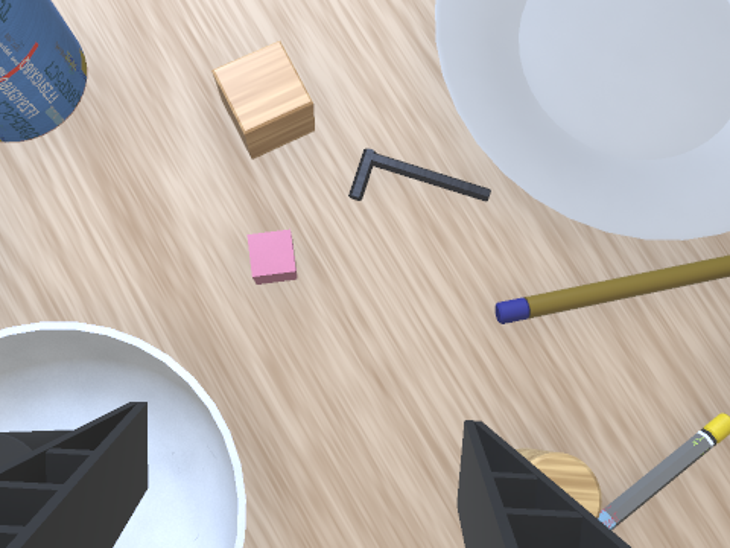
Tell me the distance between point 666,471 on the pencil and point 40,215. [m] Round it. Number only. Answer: 0.3
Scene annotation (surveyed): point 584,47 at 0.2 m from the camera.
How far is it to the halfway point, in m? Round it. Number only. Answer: 0.1
